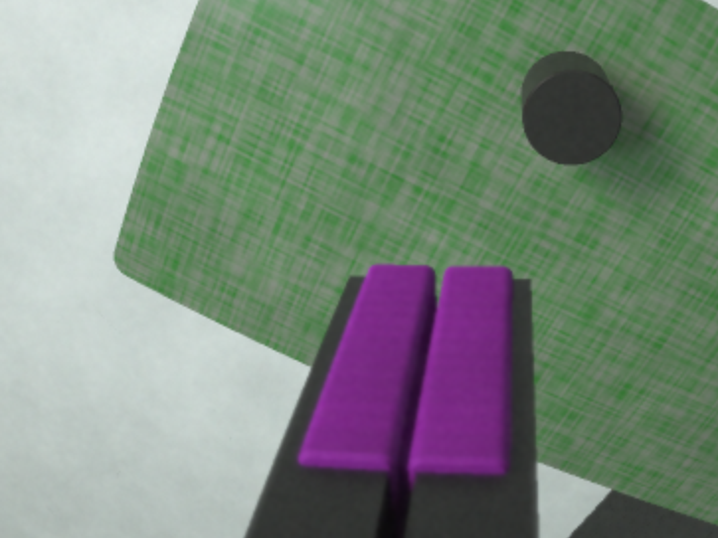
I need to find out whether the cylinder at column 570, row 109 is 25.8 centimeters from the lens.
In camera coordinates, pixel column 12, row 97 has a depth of 43.6 centimeters.
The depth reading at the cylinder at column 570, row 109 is 33.6 centimeters.
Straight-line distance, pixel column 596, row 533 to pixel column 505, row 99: 117.4 centimeters.
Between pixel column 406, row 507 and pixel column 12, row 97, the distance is 44 centimeters.
